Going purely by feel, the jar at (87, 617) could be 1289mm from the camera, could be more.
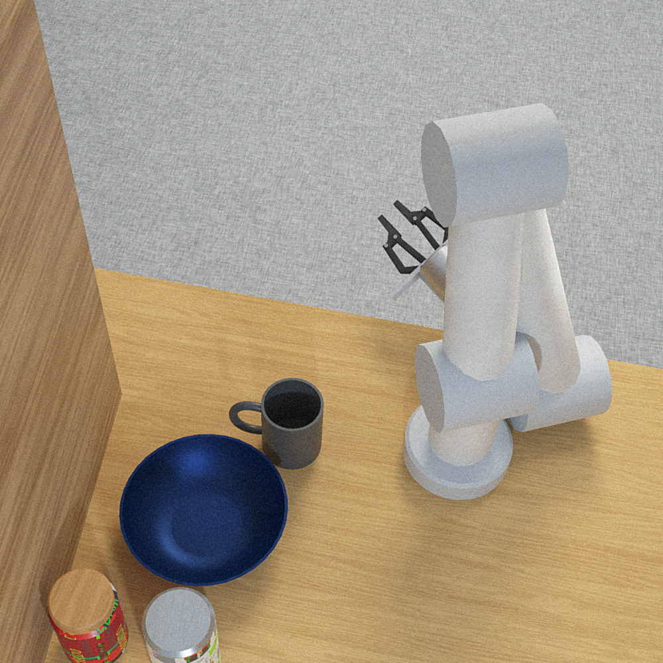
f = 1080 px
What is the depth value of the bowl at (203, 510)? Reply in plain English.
The depth is 1165mm.
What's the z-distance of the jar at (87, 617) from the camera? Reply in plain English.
Roughly 983mm.
